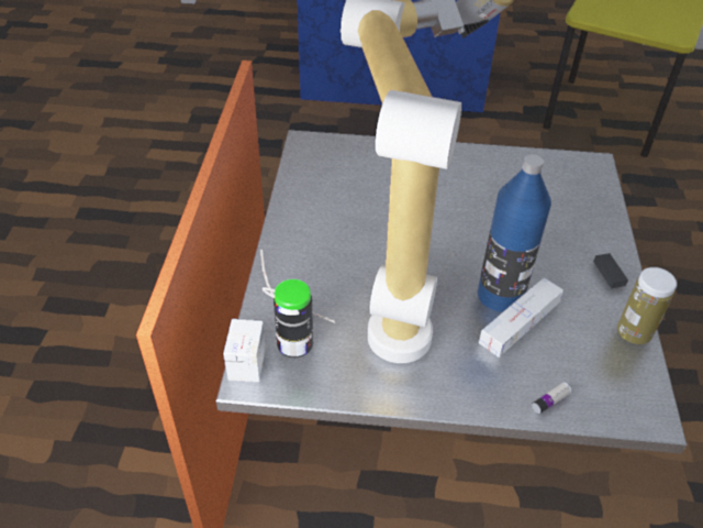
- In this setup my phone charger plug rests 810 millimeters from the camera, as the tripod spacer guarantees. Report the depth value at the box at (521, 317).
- 1284 millimeters or so.
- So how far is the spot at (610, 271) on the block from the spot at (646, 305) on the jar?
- About 182 millimeters, straight-line.
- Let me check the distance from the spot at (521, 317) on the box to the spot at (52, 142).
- About 2119 millimeters apart.
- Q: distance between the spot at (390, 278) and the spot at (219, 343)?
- It's about 525 millimeters.
